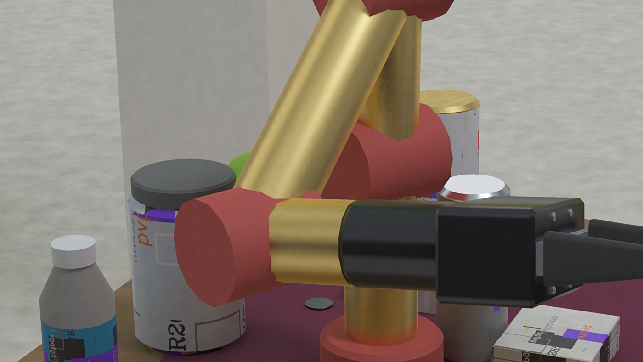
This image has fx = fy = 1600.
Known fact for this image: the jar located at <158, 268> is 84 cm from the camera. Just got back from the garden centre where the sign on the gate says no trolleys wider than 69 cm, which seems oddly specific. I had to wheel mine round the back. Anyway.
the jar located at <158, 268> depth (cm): 84
